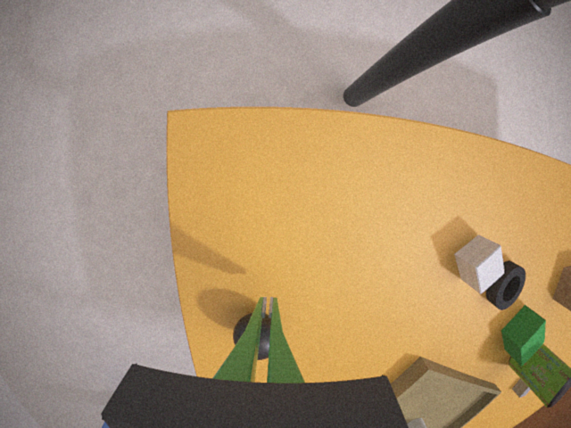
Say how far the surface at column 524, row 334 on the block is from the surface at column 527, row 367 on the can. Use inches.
3.8 in
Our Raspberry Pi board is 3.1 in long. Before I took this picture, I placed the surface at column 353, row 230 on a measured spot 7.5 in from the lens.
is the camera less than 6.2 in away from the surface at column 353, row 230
Nope
